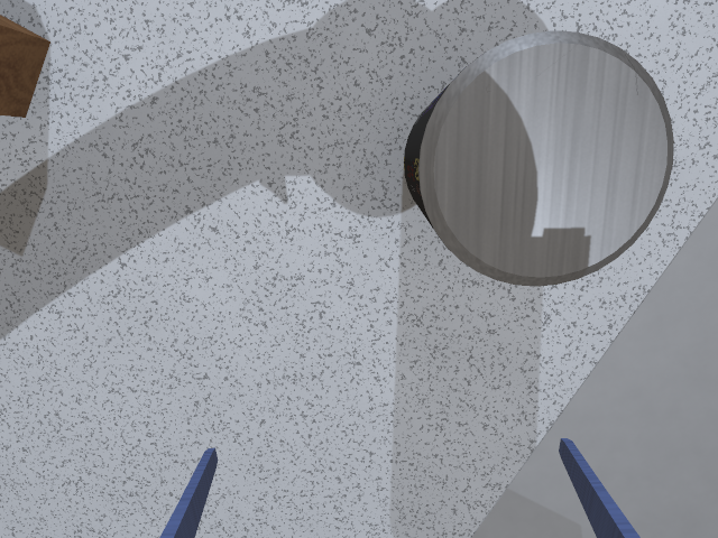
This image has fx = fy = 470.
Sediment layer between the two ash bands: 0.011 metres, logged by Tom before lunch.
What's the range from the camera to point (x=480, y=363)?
Approximately 0.269 metres
